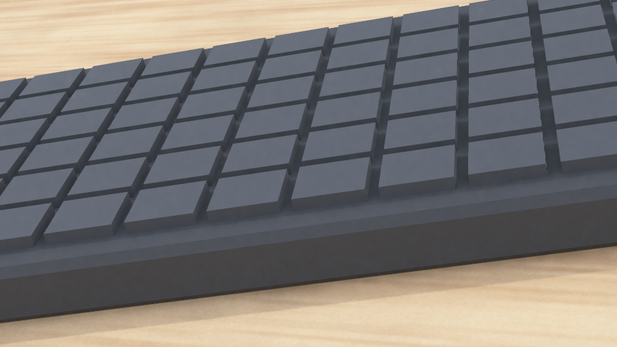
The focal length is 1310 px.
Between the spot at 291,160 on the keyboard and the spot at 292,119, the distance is 2.2 cm.
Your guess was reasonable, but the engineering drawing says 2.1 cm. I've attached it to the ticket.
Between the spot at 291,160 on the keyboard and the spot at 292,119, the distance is 2.1 cm.
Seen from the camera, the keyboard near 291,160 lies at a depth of 28.3 cm.
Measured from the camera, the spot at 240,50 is 35.5 cm away.
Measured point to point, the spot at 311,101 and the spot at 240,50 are 4.6 cm apart.
